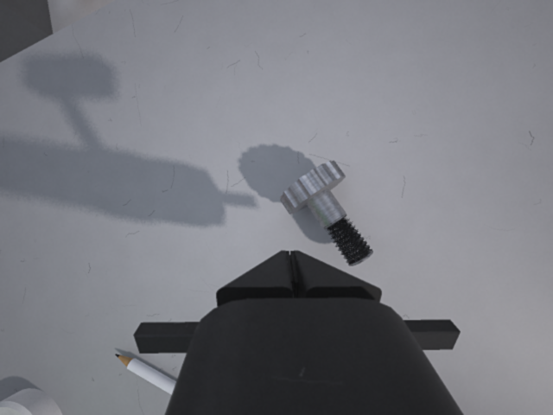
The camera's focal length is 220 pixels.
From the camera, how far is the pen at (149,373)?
0.197 m.
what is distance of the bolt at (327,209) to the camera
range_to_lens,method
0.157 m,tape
0.157 m from the camera.
